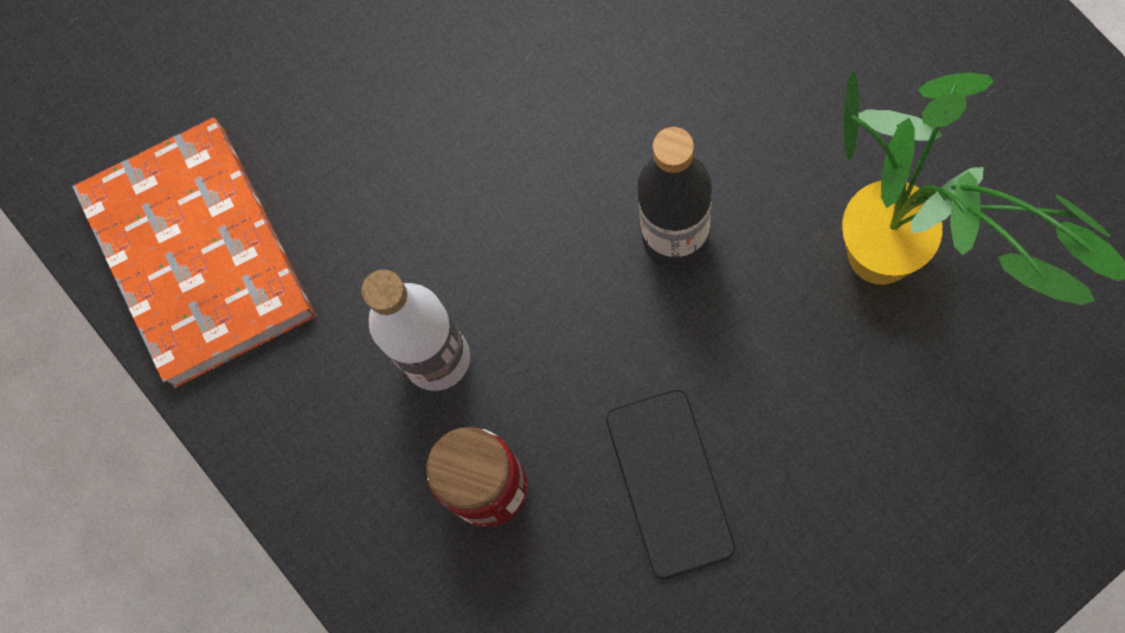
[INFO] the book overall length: 20.5 centimeters
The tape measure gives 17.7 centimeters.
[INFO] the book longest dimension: 17.7 centimeters
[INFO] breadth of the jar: 5.7 centimeters
